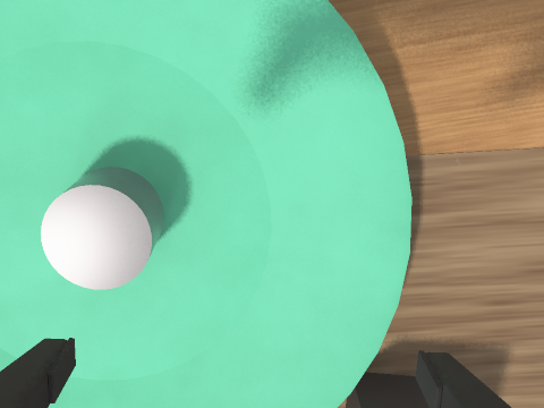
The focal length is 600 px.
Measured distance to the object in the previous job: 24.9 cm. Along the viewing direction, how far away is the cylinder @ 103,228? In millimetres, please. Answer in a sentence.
The range from the camera to the cylinder @ 103,228 is 228 mm.

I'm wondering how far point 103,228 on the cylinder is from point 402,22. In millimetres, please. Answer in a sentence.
Going straight from point 103,228 on the cylinder to point 402,22 covers 144 mm.

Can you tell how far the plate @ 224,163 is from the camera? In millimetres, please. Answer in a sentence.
The camera sees the plate @ 224,163 at a depth of 254 mm.

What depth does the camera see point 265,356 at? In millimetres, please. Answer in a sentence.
Point 265,356 has a depth from the camera of 273 mm.

